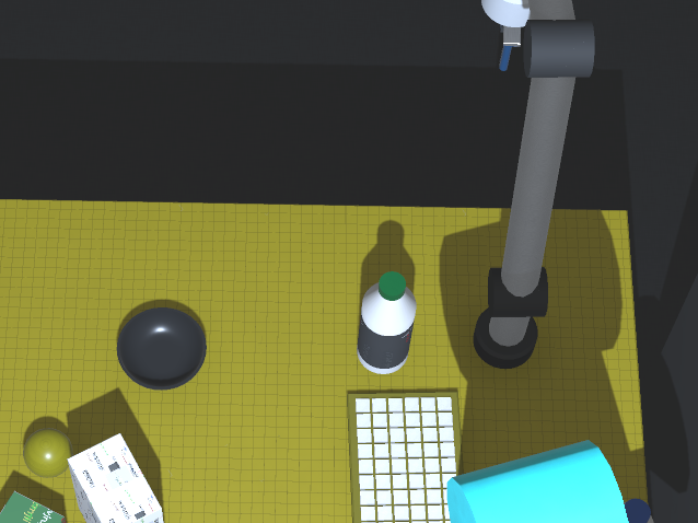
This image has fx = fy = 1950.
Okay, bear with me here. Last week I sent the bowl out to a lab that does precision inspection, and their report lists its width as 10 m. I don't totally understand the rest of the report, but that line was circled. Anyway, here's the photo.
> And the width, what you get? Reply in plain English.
10 m can't be right. It looks like about 10 cm.
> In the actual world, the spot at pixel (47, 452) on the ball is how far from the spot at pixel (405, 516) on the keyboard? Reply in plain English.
I'd say 41 cm.
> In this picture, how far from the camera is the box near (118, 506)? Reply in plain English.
206 cm from the camera.
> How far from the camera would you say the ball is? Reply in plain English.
Approximately 220 cm.
